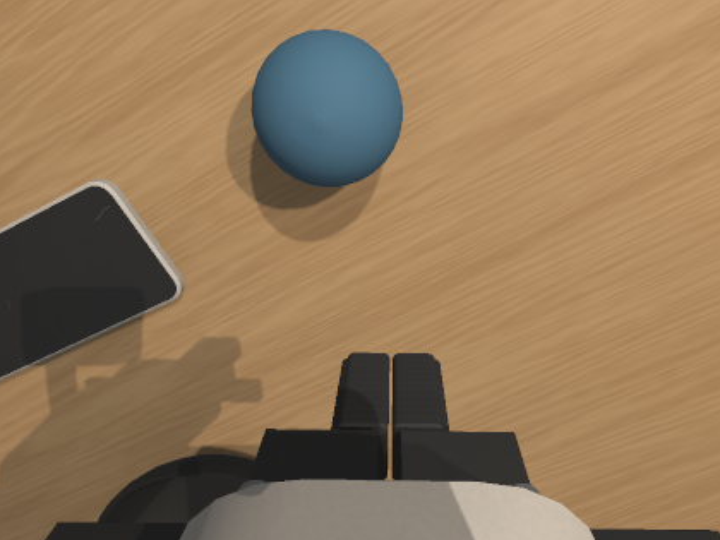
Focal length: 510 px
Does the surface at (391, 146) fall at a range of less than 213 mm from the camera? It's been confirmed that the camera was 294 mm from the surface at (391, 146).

No

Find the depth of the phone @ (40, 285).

401 mm

